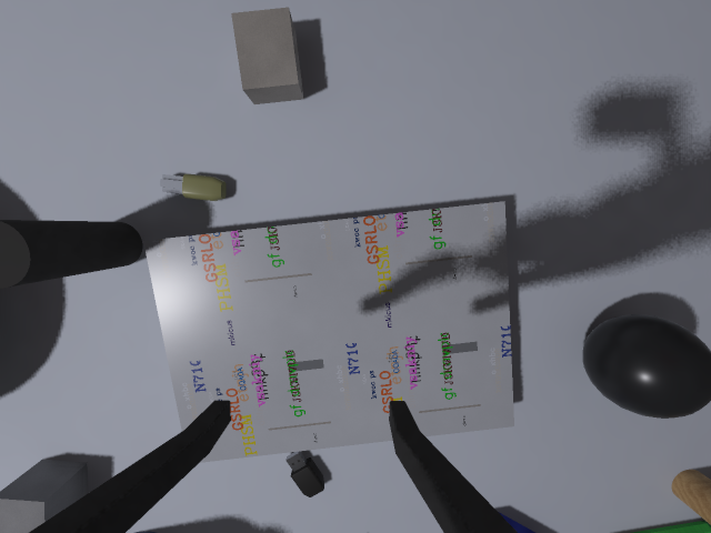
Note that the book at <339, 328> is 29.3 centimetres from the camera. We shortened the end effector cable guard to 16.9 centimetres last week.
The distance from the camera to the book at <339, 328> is 29.3 centimetres.
